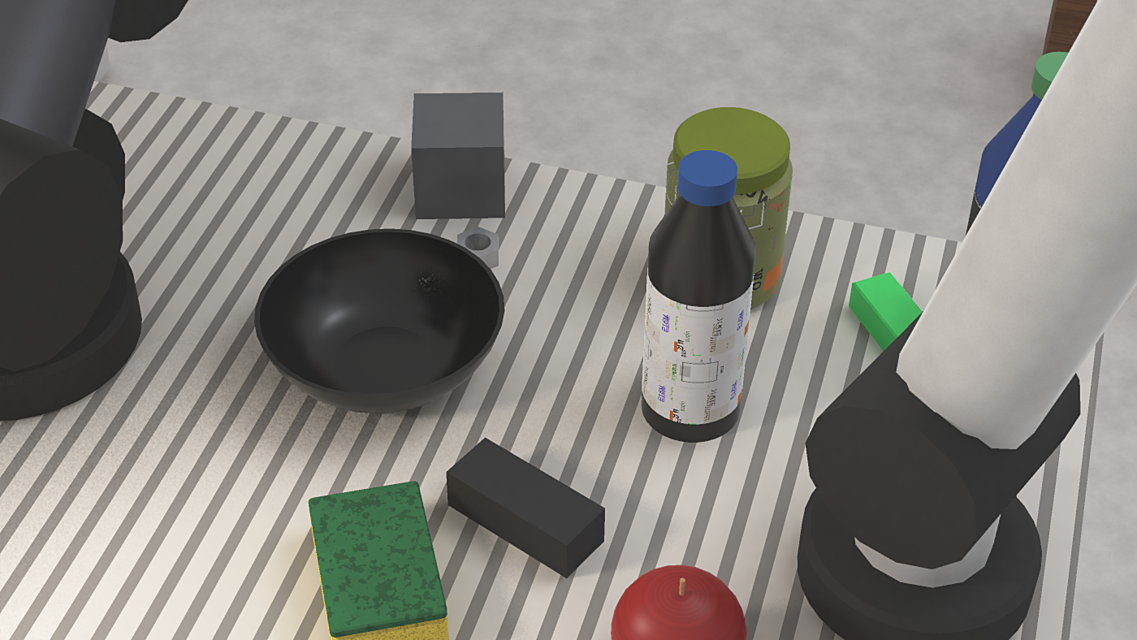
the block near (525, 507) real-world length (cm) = 8.8
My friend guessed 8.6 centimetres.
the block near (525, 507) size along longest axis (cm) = 8.8
